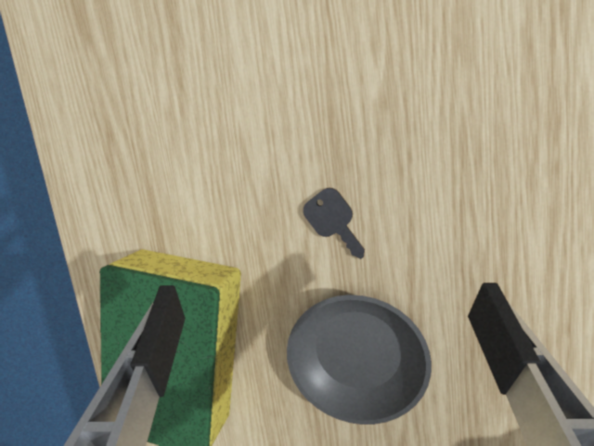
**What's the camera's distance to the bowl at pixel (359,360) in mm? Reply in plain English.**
Around 229 millimeters.

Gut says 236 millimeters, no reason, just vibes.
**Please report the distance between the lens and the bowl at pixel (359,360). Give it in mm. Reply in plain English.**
Approximately 229 millimeters.

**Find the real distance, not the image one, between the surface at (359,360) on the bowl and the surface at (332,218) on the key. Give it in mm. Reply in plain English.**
It's about 89 millimeters.

